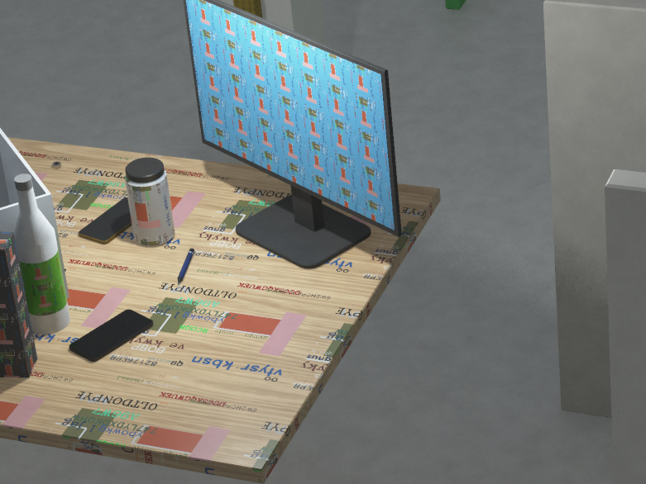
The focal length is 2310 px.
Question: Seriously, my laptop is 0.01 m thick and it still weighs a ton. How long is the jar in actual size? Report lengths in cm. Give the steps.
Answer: Depth ≈ 428.9 cm
Opposite edges: (142, 157), (156, 246)
Size in the image = √((156 − 142)² + (246 − 157)²) = 90 px
Actual size = depth × size in the image ÷ focal length = 428.9 × 90 ÷ 2310 = 16.7 cm
